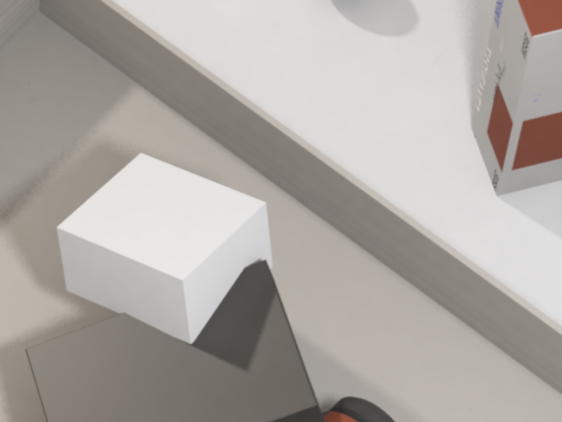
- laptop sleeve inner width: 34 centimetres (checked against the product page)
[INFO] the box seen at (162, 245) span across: 11 centimetres
